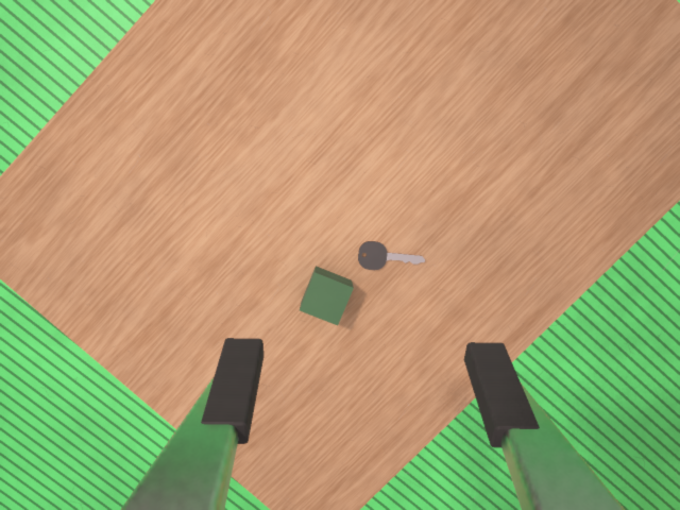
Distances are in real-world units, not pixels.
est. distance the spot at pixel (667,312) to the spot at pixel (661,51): 22.3 cm
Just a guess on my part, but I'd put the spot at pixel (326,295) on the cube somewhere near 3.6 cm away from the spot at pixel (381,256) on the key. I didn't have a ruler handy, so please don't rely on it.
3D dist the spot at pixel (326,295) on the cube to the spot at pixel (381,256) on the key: 6.2 cm
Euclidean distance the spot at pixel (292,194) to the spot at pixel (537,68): 22.7 cm
